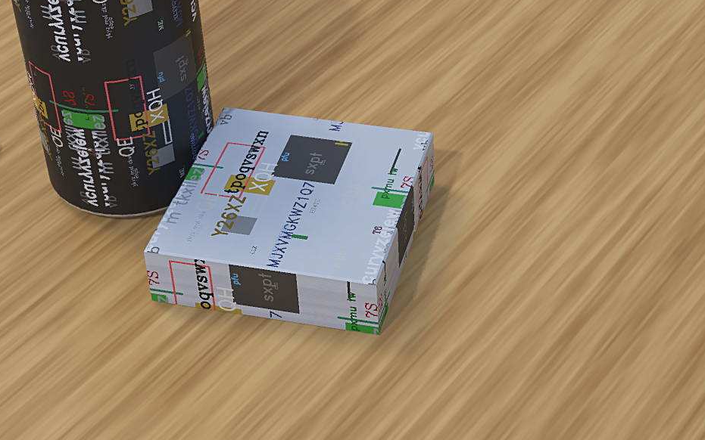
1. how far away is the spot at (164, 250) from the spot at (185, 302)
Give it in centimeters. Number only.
2.3
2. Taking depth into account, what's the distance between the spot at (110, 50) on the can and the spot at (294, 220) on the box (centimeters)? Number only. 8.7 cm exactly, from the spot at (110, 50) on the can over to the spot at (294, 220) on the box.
8.7
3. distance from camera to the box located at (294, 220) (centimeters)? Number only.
55.7
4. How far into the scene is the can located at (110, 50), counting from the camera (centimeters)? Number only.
54.8
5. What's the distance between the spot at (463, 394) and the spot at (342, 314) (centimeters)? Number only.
5.2
